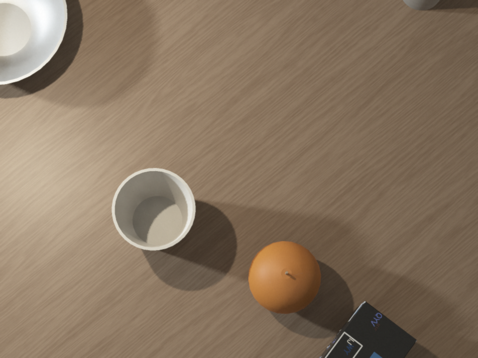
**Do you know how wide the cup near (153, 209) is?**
0.09 m

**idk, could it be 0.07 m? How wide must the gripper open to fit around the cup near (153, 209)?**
0.09 m

